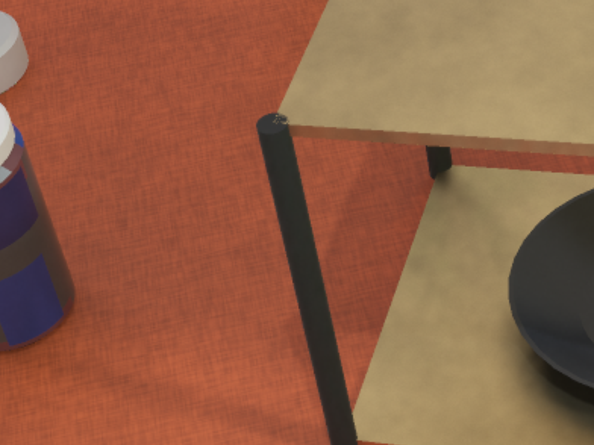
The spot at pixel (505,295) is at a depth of 106 centimetres.
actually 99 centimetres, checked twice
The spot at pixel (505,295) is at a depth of 99 centimetres.
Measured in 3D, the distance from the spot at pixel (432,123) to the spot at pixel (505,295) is 23.8 centimetres.
